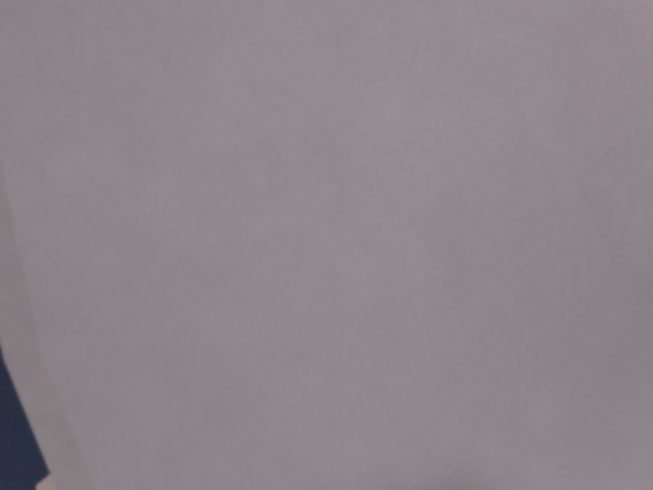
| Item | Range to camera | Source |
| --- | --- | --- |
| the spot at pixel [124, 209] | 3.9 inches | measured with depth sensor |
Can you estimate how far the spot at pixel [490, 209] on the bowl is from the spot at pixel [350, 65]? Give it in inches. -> About 1.2 inches.
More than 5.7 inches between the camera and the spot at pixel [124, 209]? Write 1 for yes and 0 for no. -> 0
